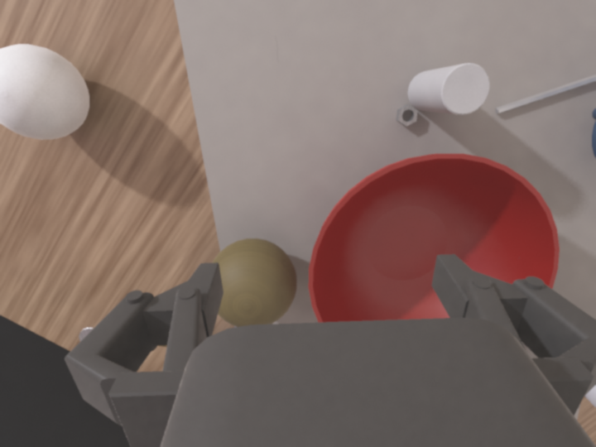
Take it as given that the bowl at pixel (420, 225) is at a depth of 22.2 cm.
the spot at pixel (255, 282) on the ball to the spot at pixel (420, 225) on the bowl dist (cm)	10.8
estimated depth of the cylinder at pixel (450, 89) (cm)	15.3
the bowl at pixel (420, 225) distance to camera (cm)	22.2
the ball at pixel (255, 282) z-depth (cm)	18.4
